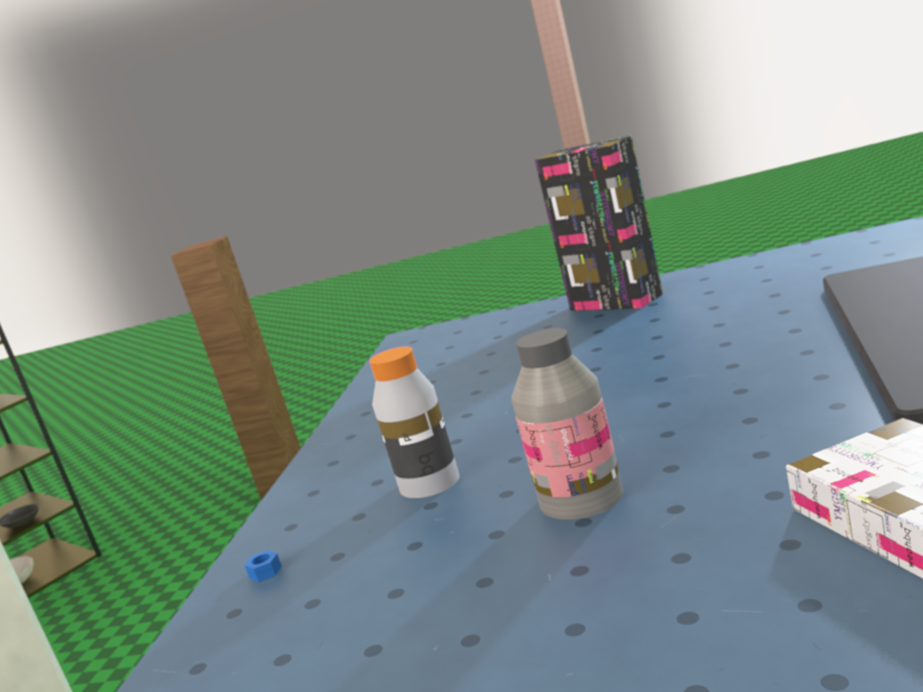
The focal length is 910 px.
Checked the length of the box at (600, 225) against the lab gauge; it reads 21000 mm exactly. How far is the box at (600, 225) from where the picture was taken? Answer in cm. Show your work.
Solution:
21000 mm can't be right, so I'll go by the picture.
Physical size: about 16.3 cm
Edge pixels: (582, 145), (615, 308)
Apparent size = sqrt((615 - 582)^2 + (308 - 145)^2) = 166 px
Distance = focal length * physical size / apparent size = 910 * 16.3 / 166 = 89.4 cm
